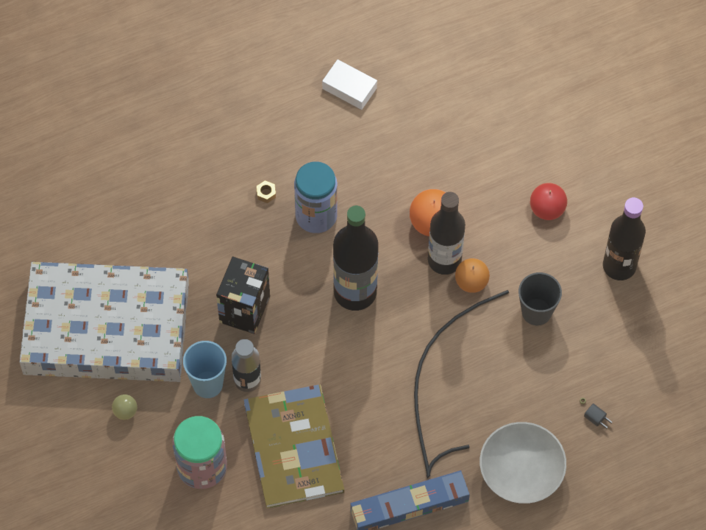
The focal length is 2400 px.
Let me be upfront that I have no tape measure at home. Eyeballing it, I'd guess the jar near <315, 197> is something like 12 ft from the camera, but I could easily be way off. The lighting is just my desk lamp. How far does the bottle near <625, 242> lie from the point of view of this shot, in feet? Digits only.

13.4

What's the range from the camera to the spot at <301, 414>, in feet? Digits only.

13.4

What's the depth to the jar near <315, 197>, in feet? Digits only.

13.6

